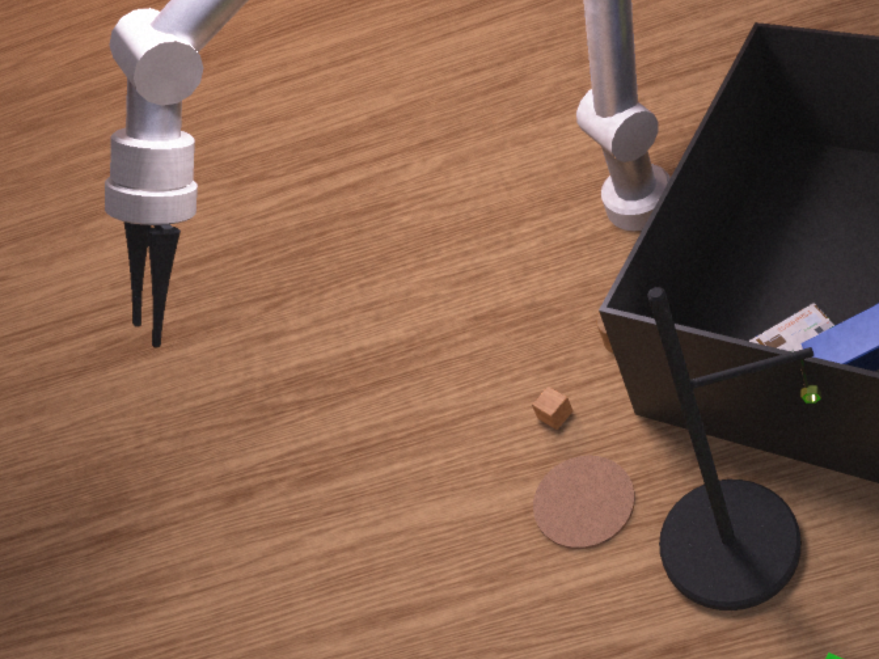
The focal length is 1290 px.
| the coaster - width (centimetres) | 9.8 |
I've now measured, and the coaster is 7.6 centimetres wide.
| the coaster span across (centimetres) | 7.6 |
